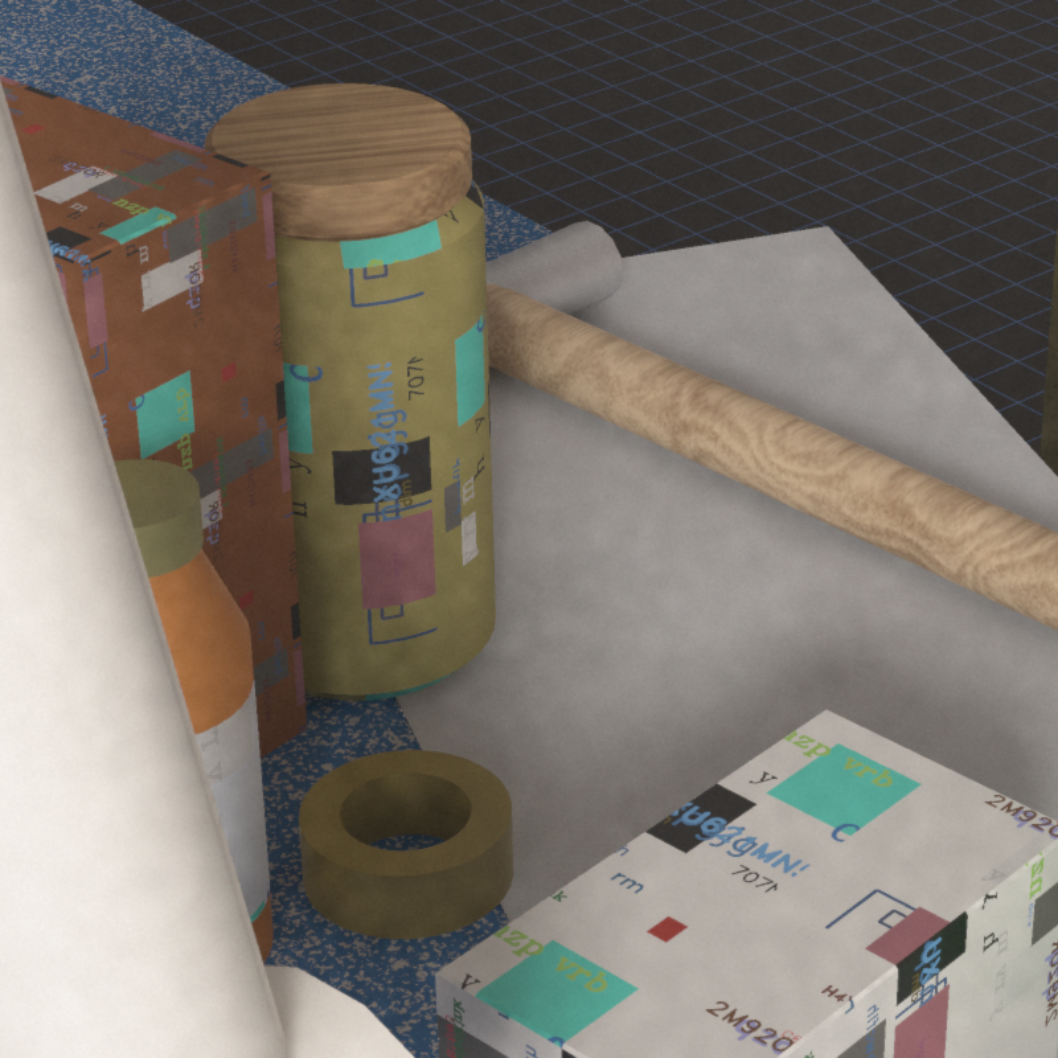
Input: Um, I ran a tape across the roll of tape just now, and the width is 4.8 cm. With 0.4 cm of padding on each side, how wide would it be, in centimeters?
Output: 5.6 cm
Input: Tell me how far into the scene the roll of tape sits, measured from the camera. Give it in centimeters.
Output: about 71.3 cm
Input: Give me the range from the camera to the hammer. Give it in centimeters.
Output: about 87.1 cm
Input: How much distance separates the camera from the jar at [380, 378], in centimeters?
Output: about 75.1 cm
